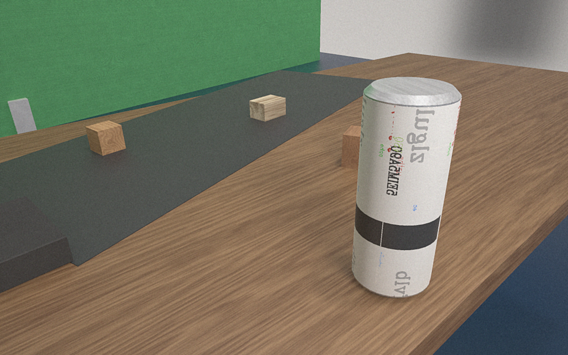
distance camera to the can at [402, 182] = 8.9 inches
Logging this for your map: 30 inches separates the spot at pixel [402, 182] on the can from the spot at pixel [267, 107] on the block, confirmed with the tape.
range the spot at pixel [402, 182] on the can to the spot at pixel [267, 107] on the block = 30 inches
